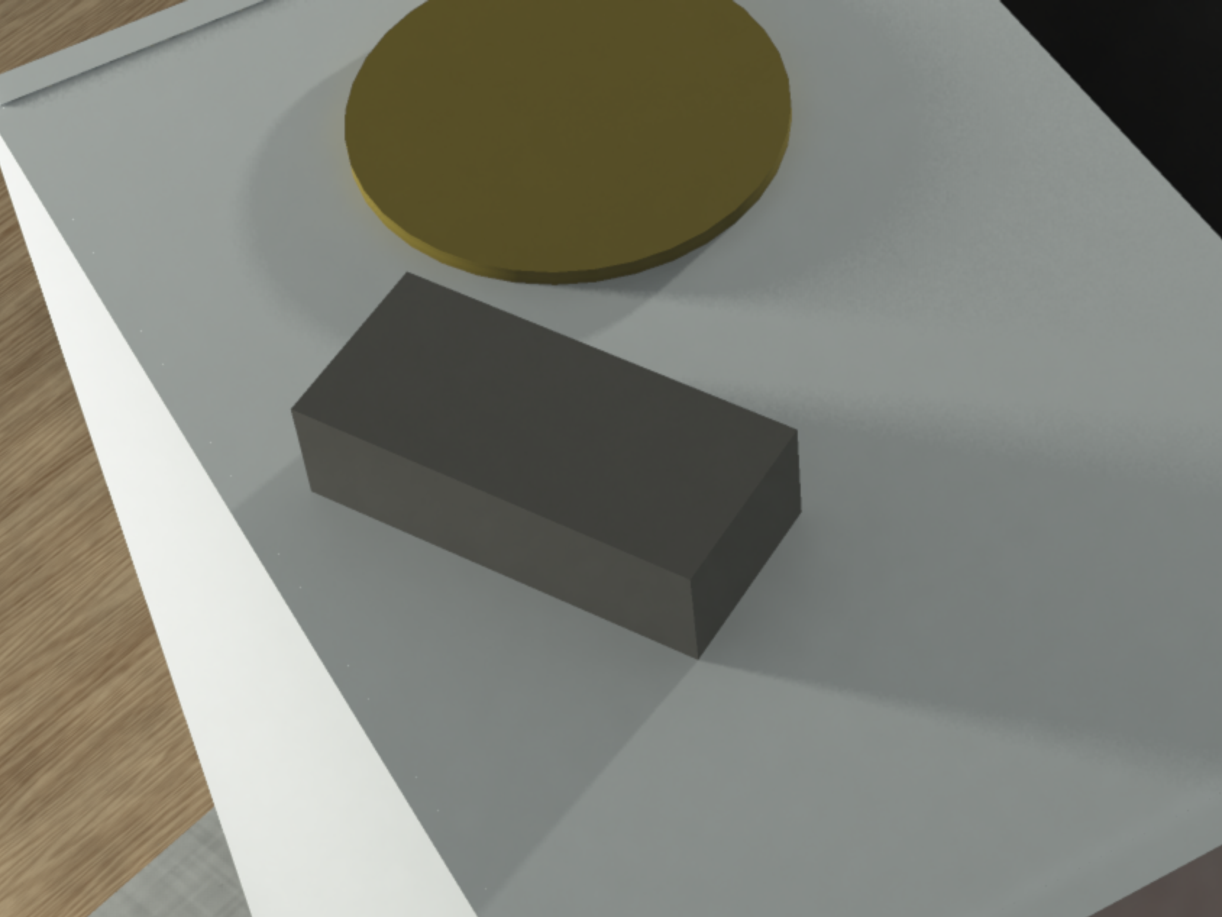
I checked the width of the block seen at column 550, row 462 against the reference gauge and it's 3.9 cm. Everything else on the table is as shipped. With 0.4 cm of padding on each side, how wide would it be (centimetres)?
4.7 cm
